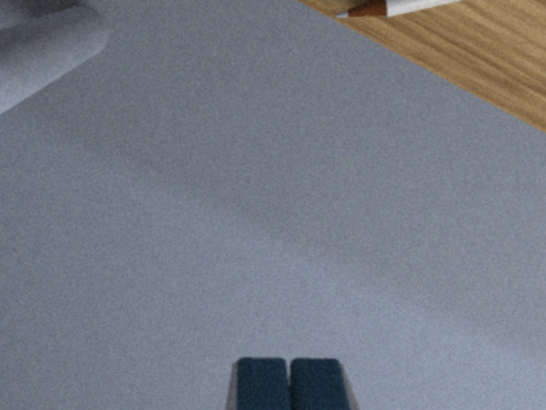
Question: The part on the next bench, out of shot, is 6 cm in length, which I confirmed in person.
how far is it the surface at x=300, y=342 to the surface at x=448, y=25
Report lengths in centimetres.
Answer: 120

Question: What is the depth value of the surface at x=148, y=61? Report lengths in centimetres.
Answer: 110

